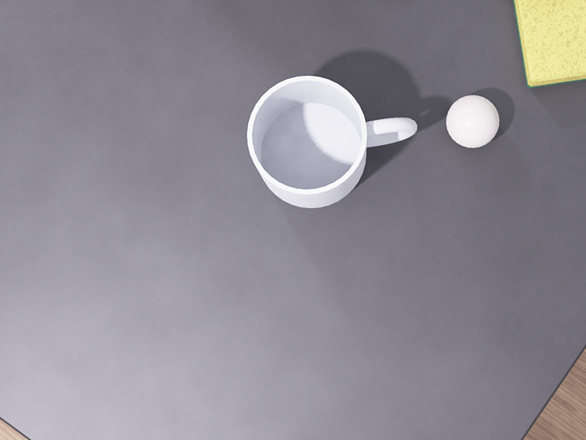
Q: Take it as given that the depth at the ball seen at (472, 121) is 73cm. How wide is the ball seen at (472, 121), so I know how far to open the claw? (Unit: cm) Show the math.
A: Depth ≈ 73.0 cm (given)
Endpoints: (446, 121), (498, 121)
Span in the image = 498 - 446 = 52 px
Focal length ≈ 1250 px
Real span = depth × span in the image / focal length = 73.0 × 52 / 1250 = 3.0 cm
